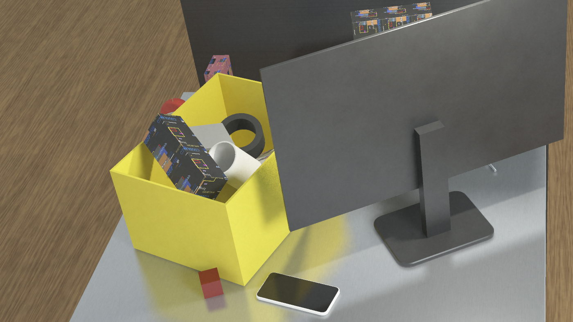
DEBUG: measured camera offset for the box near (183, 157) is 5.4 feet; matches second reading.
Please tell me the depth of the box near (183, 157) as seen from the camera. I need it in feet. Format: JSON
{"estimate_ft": 5.4}
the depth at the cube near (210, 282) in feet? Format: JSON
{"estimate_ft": 5.4}
